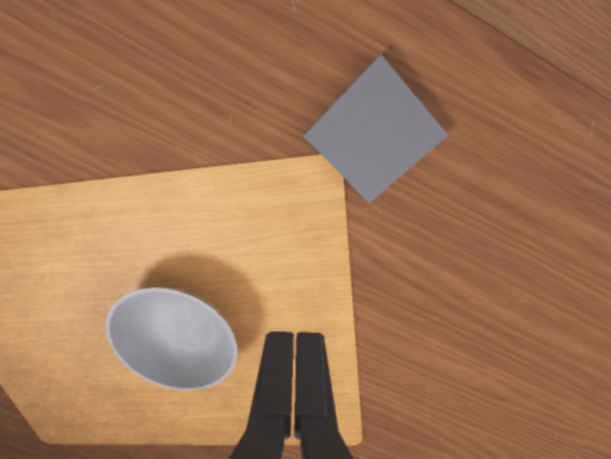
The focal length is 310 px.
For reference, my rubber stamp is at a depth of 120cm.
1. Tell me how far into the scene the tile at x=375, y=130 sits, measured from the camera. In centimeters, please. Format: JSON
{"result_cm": 19.6}
